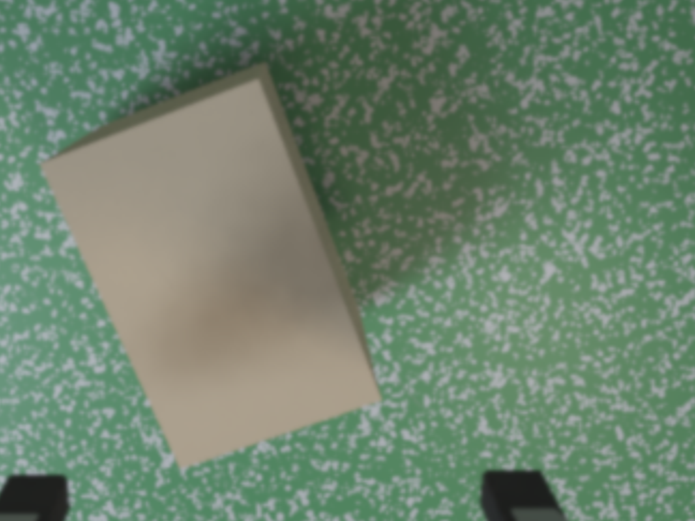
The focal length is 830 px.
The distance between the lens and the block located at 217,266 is 16 cm.
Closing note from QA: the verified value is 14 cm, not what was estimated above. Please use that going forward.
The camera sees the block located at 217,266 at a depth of 14 cm.
